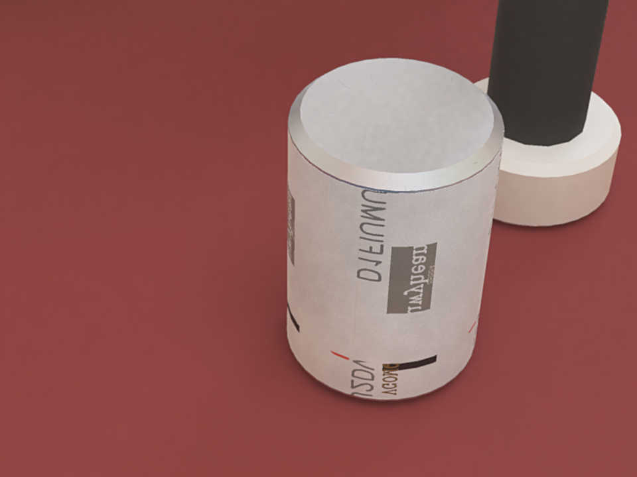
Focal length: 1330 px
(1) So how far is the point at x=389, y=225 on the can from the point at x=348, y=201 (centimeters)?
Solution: about 1.6 cm
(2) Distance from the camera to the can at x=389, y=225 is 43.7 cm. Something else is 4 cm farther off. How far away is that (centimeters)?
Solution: 47.7 cm
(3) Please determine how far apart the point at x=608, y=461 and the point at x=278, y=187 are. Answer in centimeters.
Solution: about 19.7 cm
